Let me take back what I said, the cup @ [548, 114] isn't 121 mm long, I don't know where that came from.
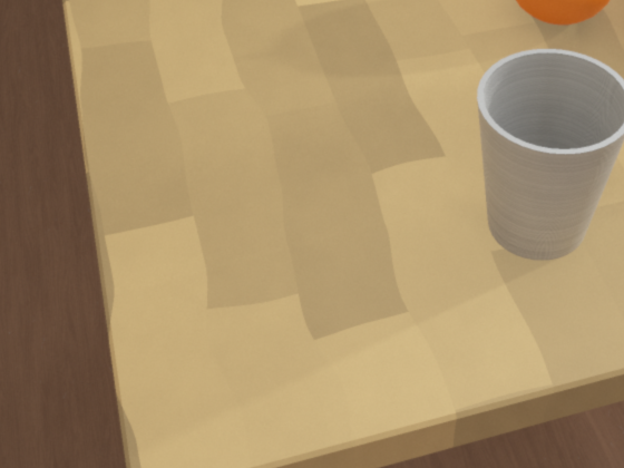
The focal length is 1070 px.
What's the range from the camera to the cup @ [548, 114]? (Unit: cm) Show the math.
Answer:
True span ≈ 10.4 cm
Opposite edges: (497, 242), (576, 53)
Span in the image = √((576 − 497)² + (242 − 53)²) = 205 px
Depth = focal length × true span ÷ span in the image = 1070 × 10.4 ÷ 205 = 54.3 cm
